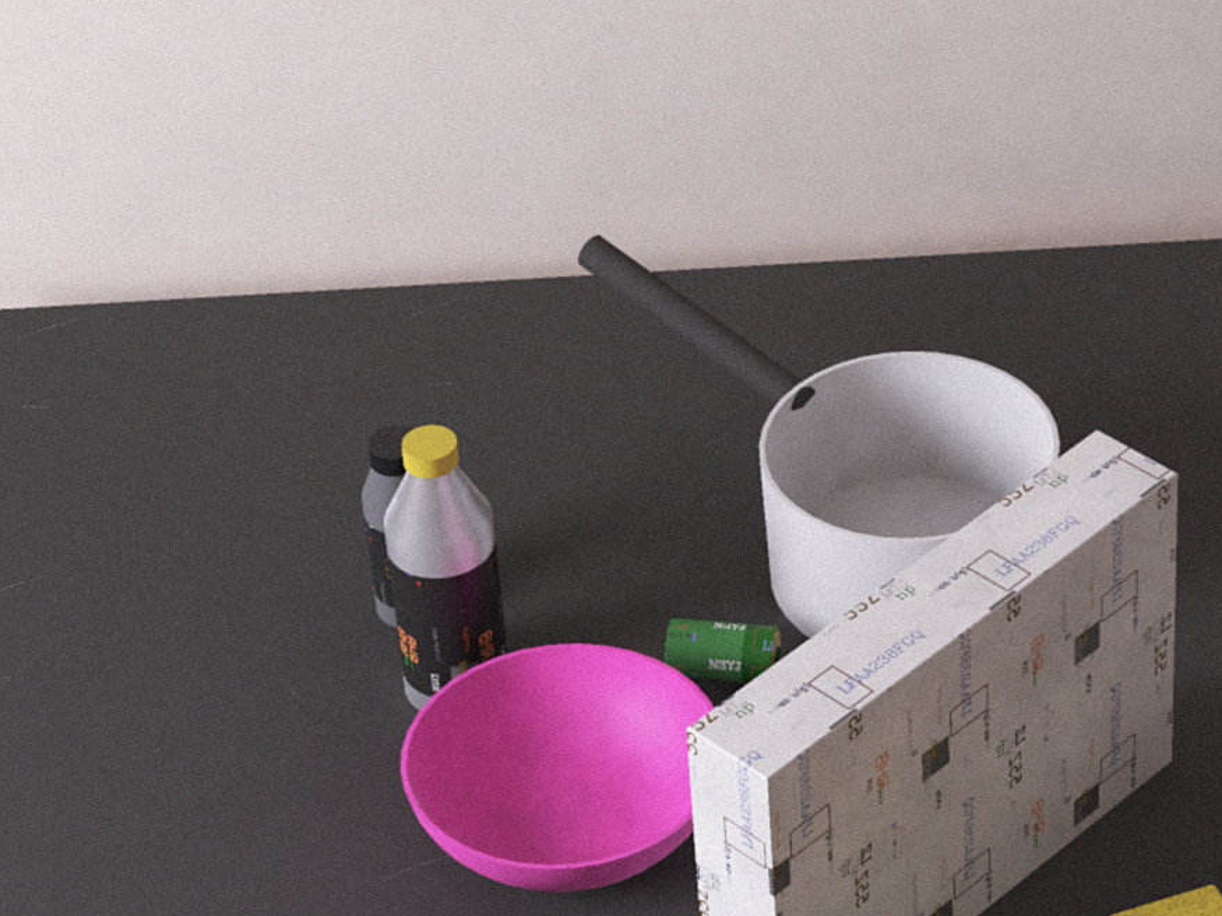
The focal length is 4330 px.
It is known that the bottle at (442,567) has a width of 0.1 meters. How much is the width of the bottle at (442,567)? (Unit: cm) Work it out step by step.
True size ≈ 10.0 cm (your figure)
There's nothing to calculate: the width is 10.0 cm.
